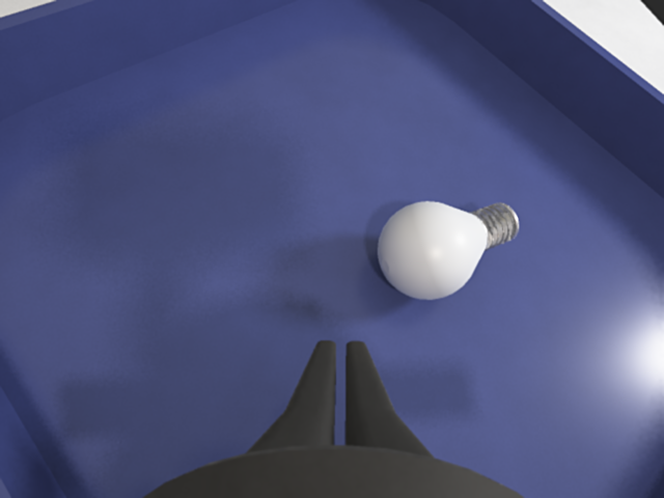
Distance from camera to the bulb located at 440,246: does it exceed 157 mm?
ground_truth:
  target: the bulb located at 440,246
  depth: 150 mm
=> Nope
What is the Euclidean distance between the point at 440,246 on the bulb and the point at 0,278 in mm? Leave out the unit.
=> 147
